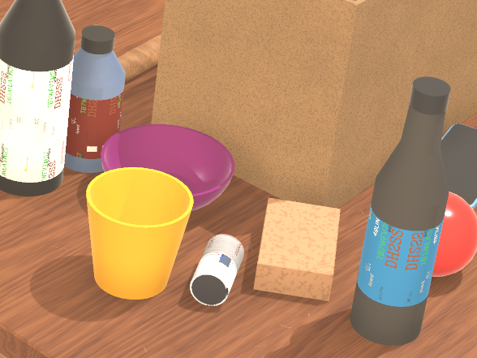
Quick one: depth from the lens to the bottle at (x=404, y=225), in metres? 1.51 m
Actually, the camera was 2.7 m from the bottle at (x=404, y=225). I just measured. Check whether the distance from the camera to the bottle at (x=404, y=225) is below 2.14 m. no
